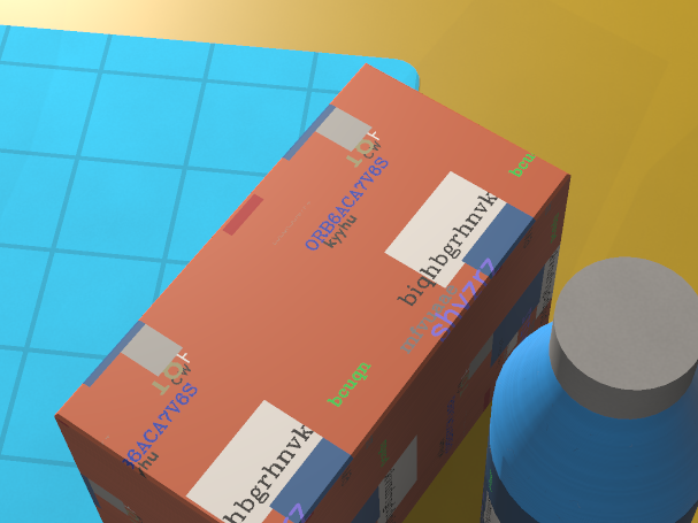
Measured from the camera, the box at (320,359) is 37 centimetres away.
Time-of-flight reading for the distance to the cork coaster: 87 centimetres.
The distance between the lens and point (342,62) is 51 centimetres.
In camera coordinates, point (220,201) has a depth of 48 centimetres.
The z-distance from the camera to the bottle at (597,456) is 32 centimetres.
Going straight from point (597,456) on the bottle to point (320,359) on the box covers 8 centimetres.
